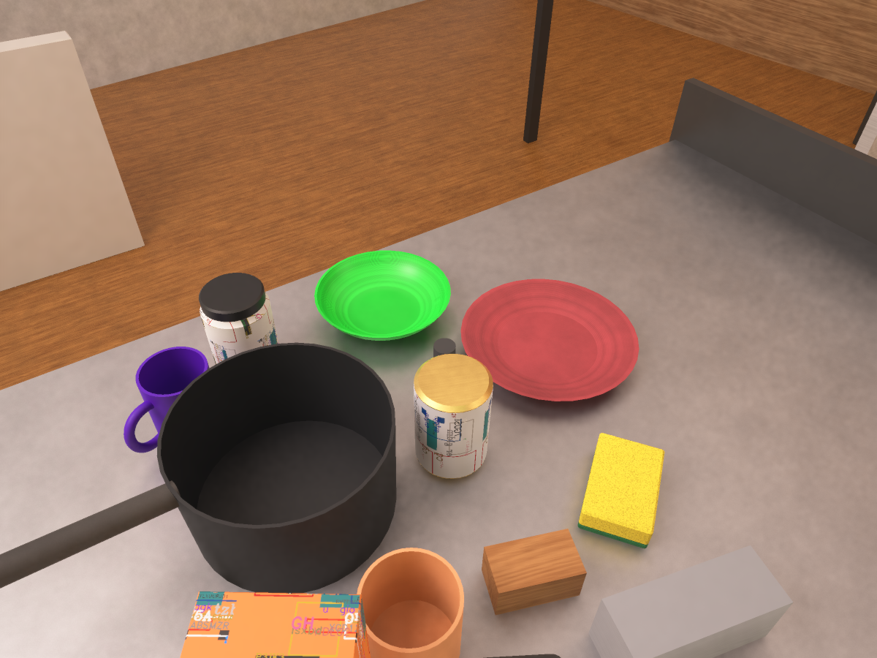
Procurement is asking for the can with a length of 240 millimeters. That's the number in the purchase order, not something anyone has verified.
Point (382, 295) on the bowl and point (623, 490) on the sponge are 398 millimeters apart.
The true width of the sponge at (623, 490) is 66 millimeters.
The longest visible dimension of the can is 125 millimeters.
